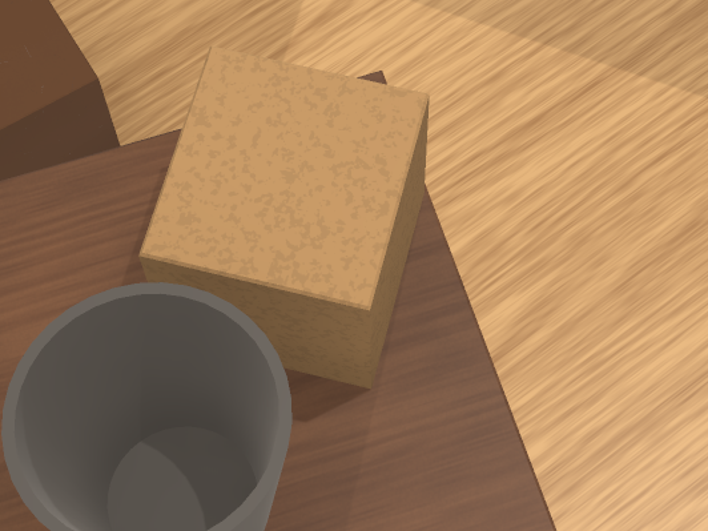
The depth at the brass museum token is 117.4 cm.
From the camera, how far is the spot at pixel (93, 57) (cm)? It's roughly 59.1 cm from the lens.
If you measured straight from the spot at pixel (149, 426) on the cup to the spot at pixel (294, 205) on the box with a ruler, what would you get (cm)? About 8.1 cm apart.
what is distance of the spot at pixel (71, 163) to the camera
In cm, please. I'd say 49.9 cm.
